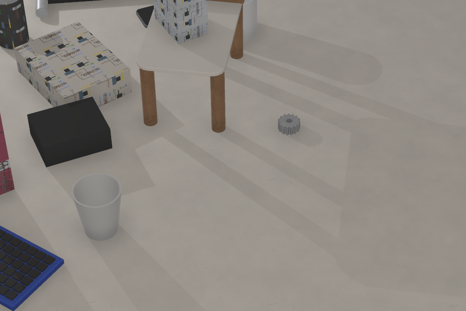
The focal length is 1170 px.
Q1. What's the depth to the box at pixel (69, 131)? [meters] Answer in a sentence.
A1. The z-distance from the camera to the box at pixel (69, 131) is 2.2 meters.

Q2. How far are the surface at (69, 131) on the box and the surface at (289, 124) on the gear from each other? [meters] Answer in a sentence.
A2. The Euclidean distance from the surface at (69, 131) on the box to the surface at (289, 124) on the gear measures 0.4 meters.

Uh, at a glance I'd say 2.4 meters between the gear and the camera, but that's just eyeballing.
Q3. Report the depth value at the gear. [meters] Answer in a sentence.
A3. The camera sees the gear at a depth of 2.3 meters.

